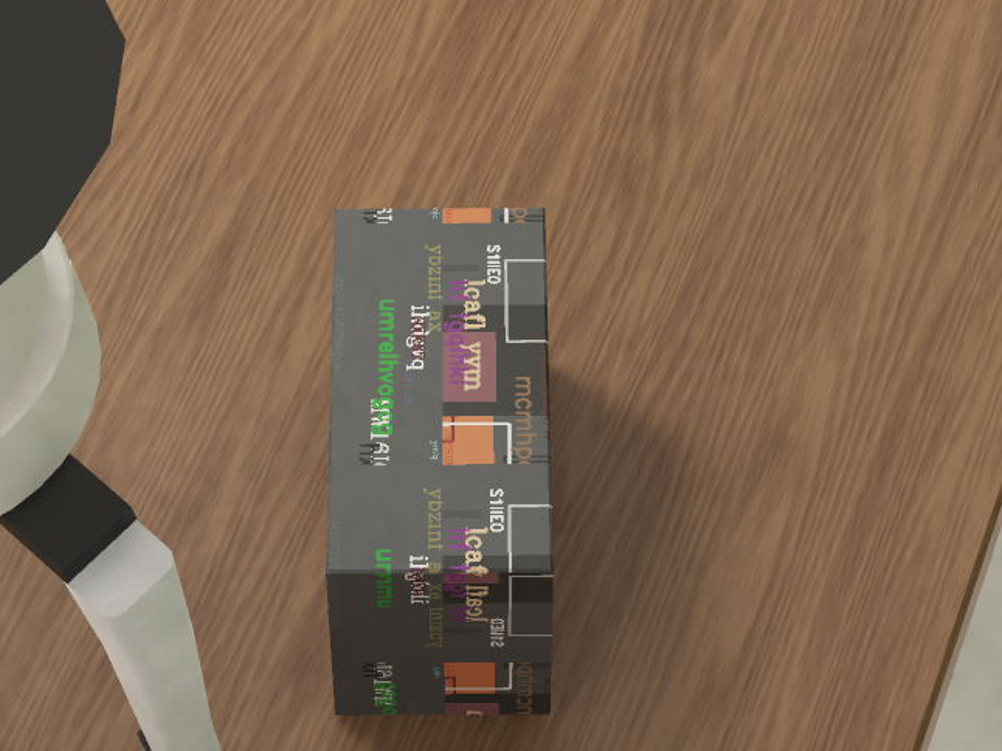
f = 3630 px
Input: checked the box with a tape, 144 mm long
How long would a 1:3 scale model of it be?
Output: That would be 48 mm.
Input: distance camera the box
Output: The depth is 988 mm.
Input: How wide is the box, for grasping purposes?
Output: 60 mm wide.
